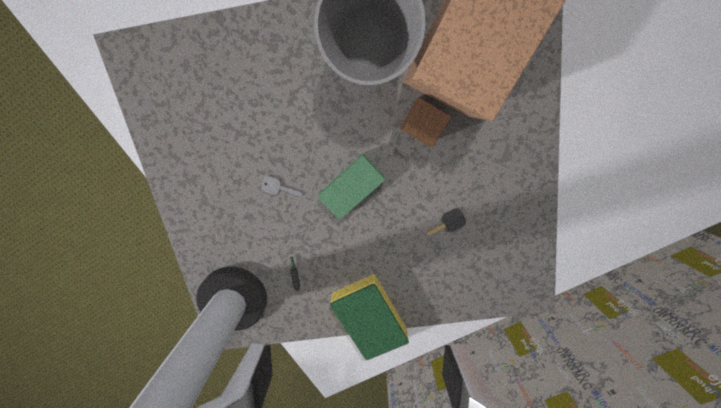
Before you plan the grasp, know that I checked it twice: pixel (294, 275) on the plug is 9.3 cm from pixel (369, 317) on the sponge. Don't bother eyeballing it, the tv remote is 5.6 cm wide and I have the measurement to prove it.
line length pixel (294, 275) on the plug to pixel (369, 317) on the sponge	9.3 cm.
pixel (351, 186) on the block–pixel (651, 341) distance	49.5 cm.
